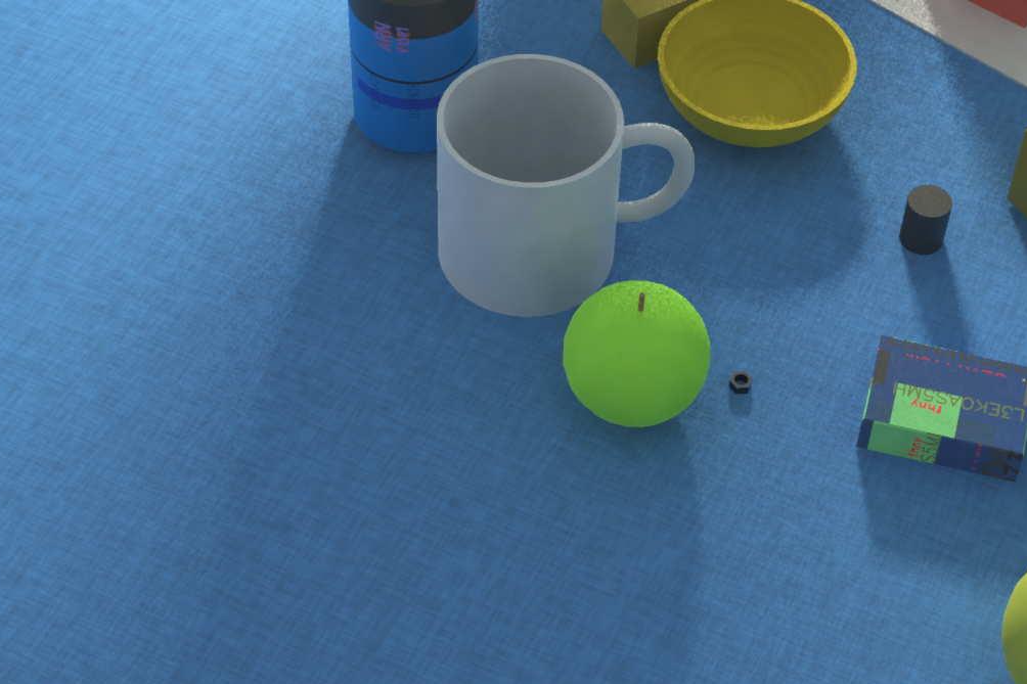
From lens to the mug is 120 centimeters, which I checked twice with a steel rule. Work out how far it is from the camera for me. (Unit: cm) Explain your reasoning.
Depth ≈ 120.0 cm (as stated)
So the depth is 120.0 cm.
